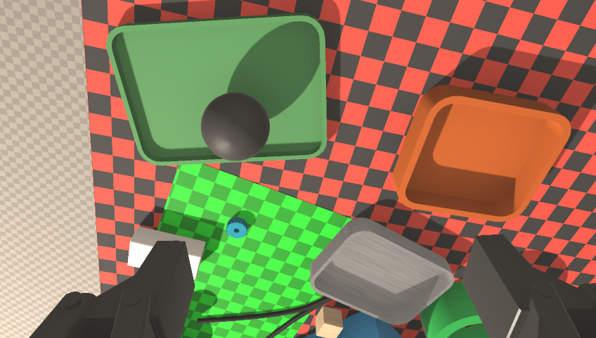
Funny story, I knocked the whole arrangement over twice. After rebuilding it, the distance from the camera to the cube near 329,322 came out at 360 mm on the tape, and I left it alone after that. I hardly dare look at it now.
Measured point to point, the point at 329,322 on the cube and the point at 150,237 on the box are 181 mm apart.
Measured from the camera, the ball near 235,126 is 226 mm away.
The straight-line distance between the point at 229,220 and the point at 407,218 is 149 mm.
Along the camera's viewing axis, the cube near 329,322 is 360 mm out.
